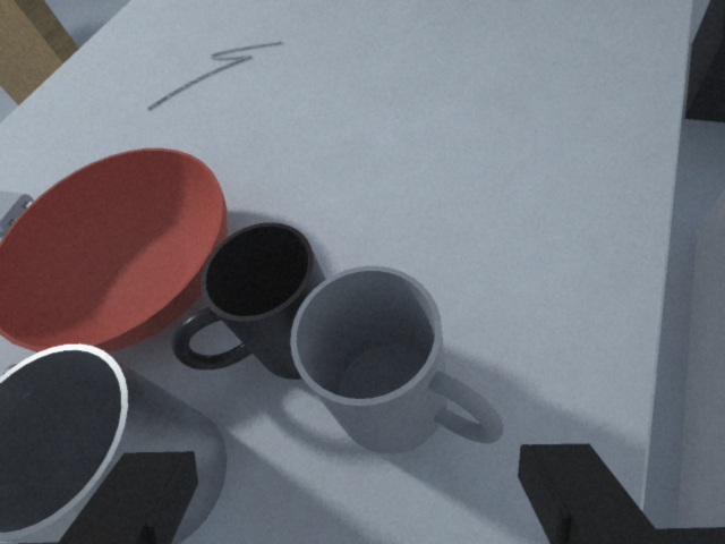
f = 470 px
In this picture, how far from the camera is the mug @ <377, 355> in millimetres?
~320 mm
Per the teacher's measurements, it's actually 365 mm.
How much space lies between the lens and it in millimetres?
365 mm
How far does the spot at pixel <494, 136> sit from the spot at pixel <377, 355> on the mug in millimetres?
~259 mm
